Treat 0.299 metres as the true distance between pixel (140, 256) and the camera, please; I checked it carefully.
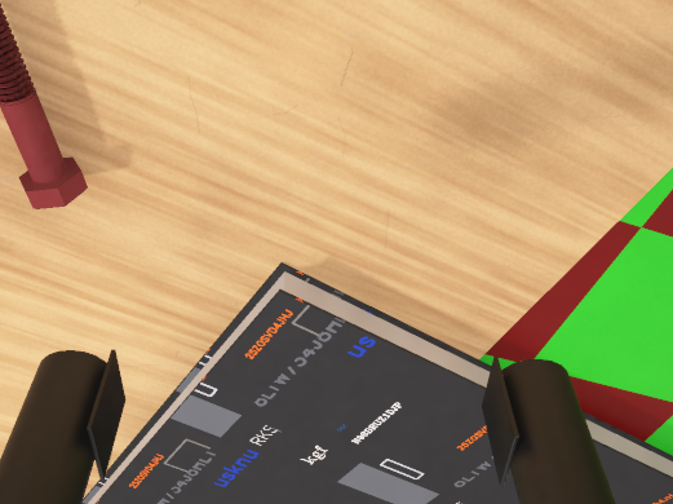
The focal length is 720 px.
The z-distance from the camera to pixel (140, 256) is 0.299 metres.
